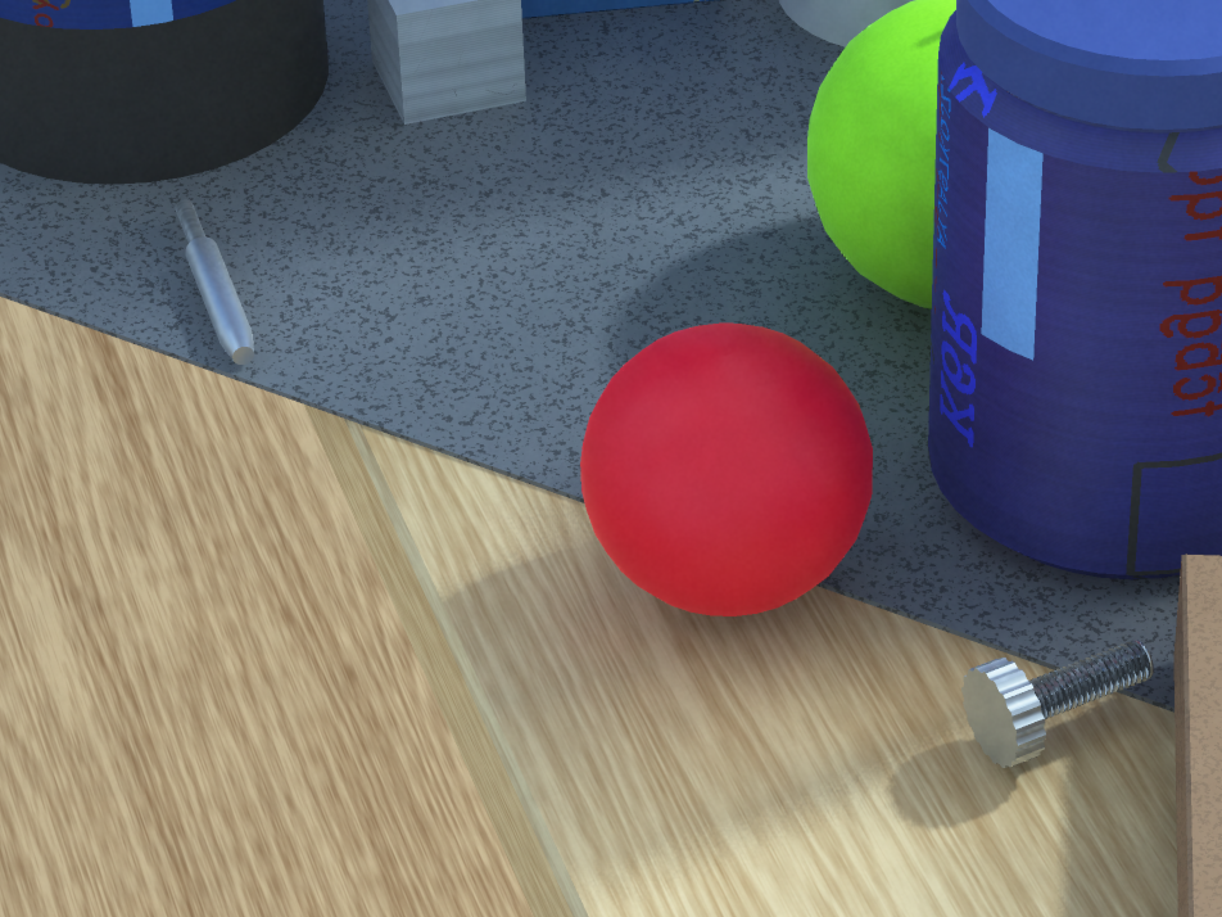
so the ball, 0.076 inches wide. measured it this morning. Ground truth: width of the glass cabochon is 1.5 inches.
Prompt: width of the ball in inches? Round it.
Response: That 0.076 inches doesn't fit this picture. I'd estimate 2 inches.

